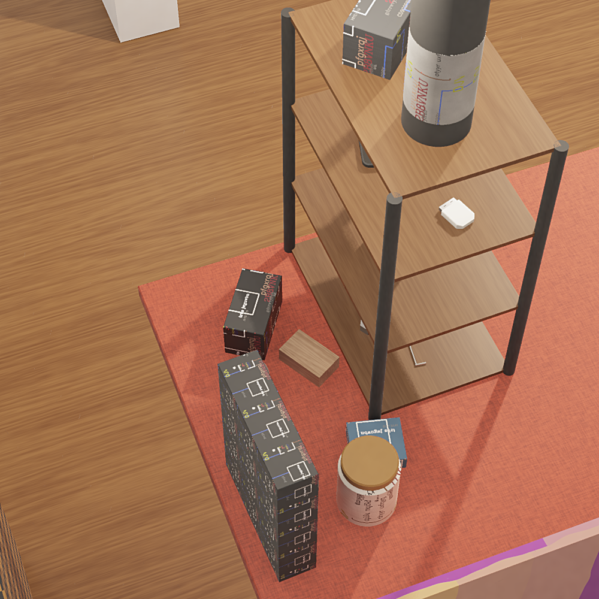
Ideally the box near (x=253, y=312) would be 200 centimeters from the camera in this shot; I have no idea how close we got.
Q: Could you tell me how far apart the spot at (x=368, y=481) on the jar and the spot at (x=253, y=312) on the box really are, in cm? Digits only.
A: 36
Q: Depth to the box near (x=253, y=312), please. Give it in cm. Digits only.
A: 209
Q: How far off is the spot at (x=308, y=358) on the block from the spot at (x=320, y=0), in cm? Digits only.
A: 185
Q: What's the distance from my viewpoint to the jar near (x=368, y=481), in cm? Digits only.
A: 187
